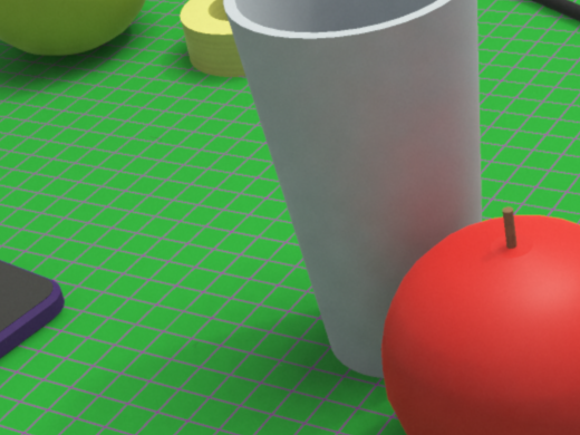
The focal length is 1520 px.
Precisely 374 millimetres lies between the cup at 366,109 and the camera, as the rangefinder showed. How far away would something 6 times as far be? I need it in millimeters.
2244 millimetres
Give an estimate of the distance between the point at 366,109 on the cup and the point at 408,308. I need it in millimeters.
around 51 millimetres
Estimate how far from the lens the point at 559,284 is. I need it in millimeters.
around 347 millimetres
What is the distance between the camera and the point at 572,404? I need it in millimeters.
around 342 millimetres
